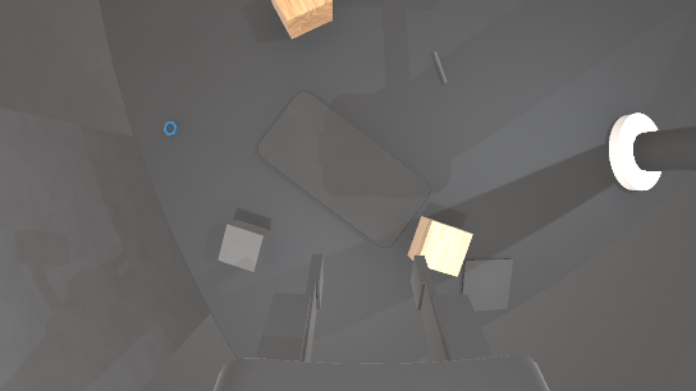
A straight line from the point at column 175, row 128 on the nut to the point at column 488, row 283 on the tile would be 33 cm long.
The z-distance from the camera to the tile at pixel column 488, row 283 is 32 cm.
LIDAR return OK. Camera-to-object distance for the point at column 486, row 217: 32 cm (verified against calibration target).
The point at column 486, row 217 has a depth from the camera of 32 cm.
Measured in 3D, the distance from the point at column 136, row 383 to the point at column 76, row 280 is 22 cm.
